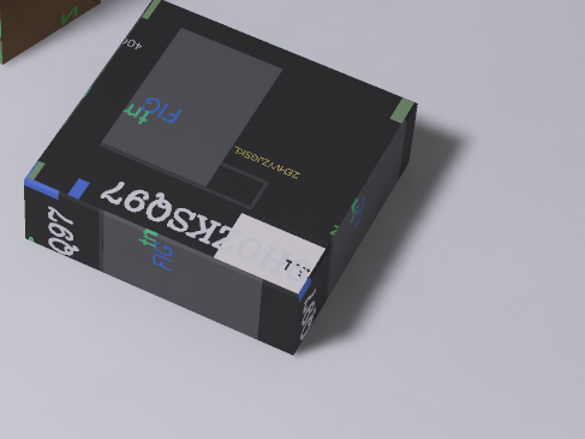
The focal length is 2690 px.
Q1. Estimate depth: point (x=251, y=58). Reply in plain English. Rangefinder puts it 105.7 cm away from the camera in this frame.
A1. The stated value is 105.7 cm.

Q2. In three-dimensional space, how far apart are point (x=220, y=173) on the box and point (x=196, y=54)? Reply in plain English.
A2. 6 cm

